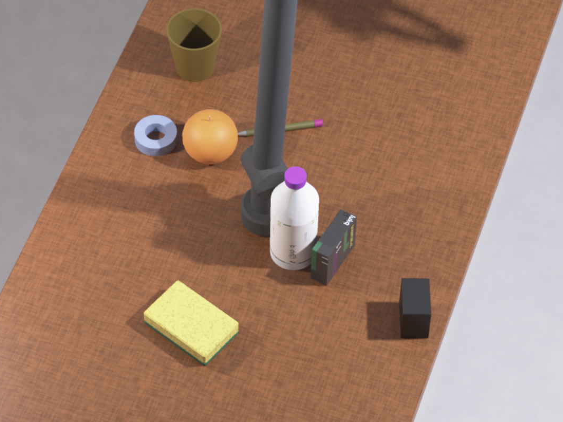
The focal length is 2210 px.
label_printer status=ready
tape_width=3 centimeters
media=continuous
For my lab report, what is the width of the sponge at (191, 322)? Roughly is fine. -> about 8 centimeters
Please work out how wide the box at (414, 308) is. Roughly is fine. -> about 4 centimeters
